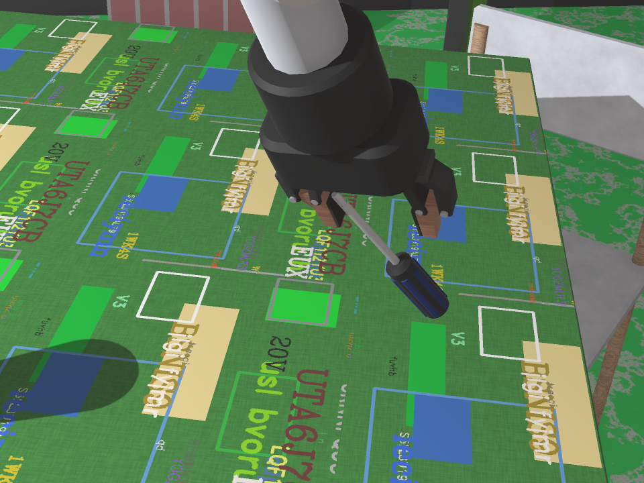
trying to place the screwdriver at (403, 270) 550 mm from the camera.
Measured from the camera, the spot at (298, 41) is 431 mm away.
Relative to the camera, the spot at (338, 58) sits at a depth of 447 mm.
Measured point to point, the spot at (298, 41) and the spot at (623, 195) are 2588 mm apart.
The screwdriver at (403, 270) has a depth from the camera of 616 mm.
